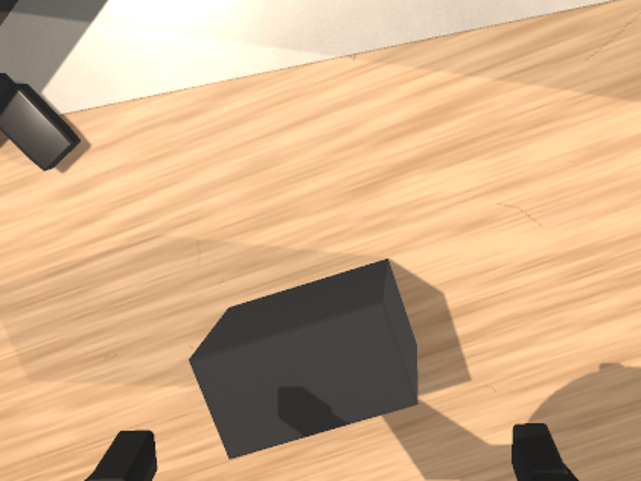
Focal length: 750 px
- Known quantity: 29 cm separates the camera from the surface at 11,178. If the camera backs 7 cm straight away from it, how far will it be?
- 36 cm
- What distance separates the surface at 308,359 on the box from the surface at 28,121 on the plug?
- approximately 13.1 cm
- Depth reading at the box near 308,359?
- approximately 23.4 cm
